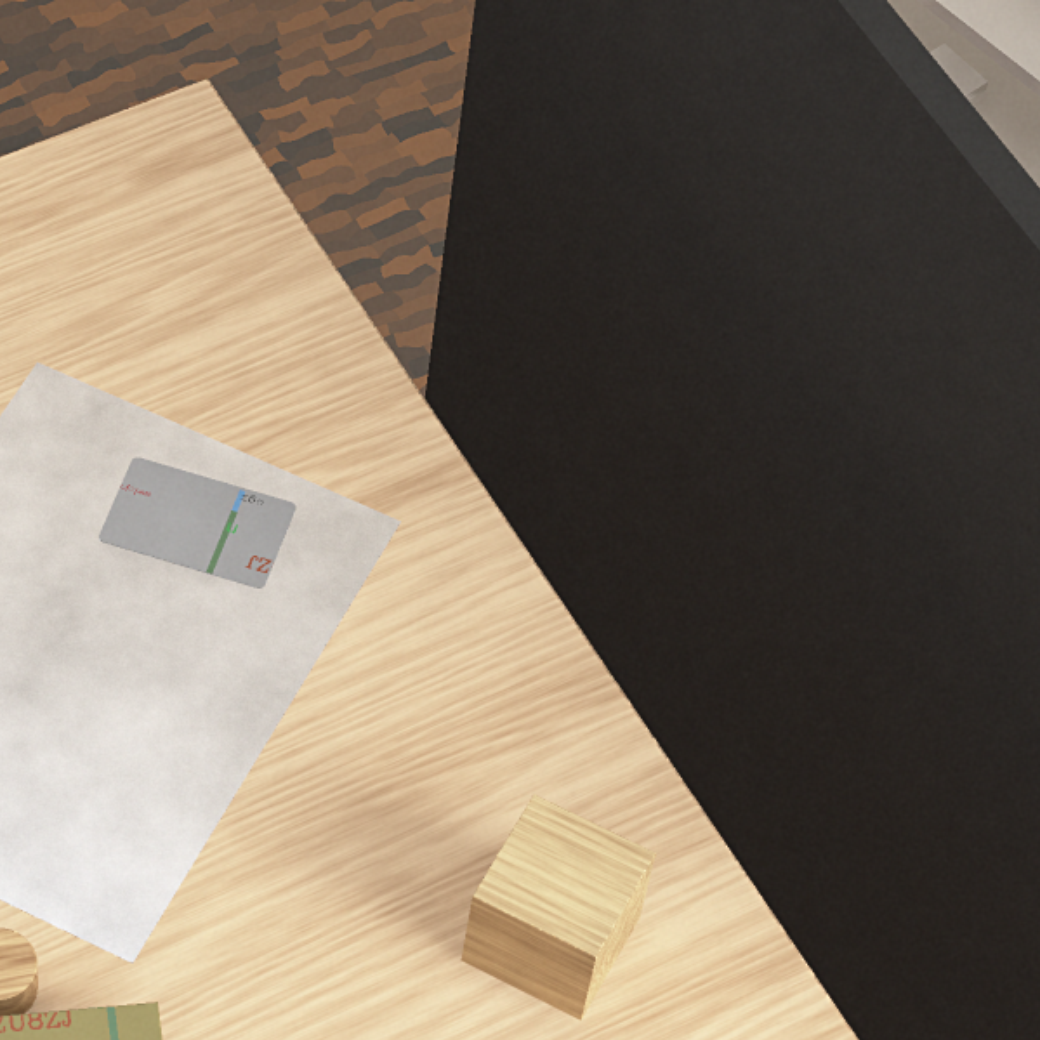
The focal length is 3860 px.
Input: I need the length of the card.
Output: ~0.08 m
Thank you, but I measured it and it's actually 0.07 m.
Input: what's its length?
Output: 0.07 m
